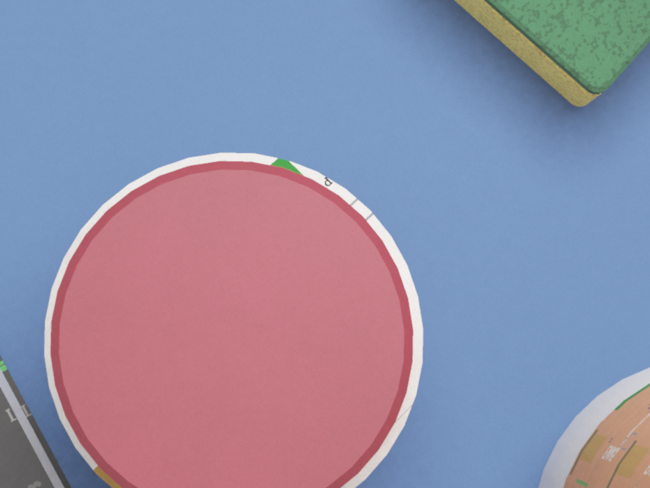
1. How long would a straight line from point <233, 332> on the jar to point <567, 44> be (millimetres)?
125
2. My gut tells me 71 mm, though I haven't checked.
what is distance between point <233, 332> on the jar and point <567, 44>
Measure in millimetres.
125
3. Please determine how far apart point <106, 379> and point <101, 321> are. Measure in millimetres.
12
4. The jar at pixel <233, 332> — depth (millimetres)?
422
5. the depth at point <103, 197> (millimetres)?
525
